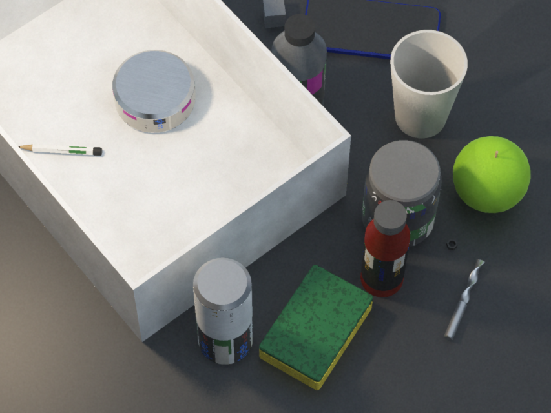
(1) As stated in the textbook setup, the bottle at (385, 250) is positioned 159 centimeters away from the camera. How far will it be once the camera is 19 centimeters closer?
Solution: It works out to 140 centimeters.
